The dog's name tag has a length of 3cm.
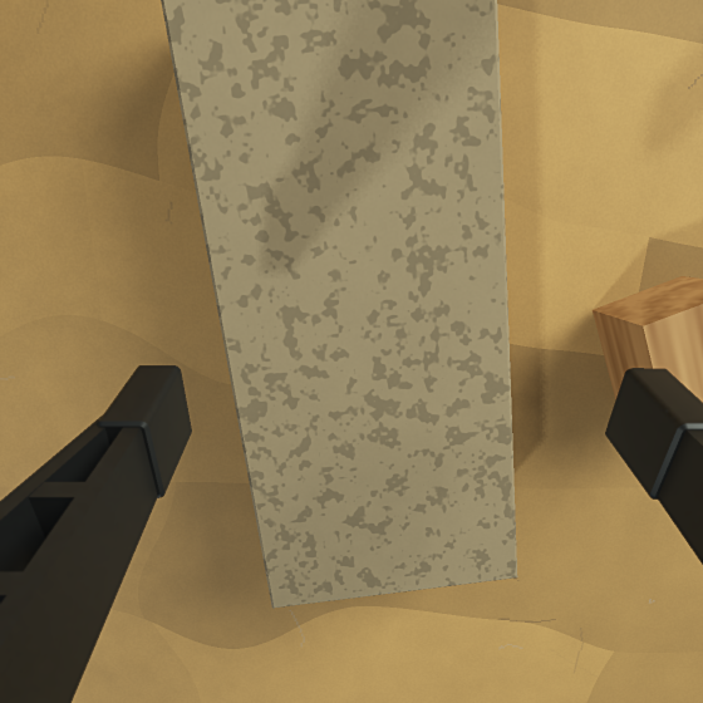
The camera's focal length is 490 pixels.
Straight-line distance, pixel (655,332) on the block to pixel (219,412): 12.9cm.
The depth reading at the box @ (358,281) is 11.6cm.
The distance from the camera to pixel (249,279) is 11.5cm.
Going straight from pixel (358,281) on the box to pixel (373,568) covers 7.8cm.
